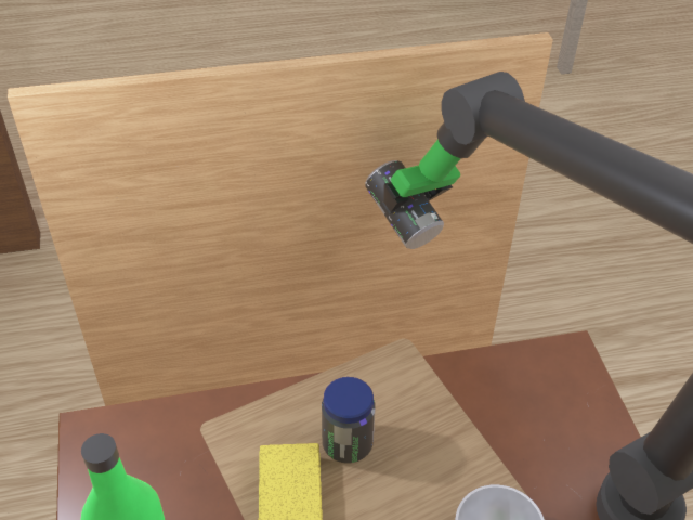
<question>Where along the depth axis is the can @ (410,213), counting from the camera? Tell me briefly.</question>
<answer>Roughly 1282mm from the viewpoint.</answer>
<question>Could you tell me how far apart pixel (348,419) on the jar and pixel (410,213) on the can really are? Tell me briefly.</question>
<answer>358mm</answer>
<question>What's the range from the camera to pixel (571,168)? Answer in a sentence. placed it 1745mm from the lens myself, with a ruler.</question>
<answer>You said it's 1745mm.</answer>
